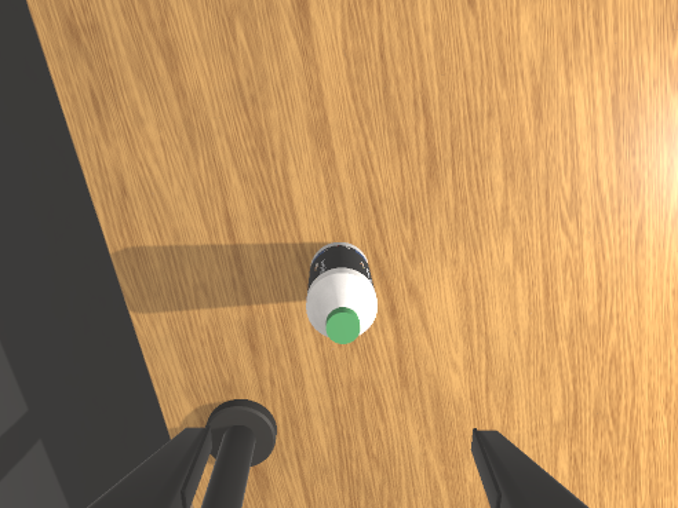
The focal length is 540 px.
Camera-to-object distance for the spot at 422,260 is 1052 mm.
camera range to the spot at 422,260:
1052 mm.
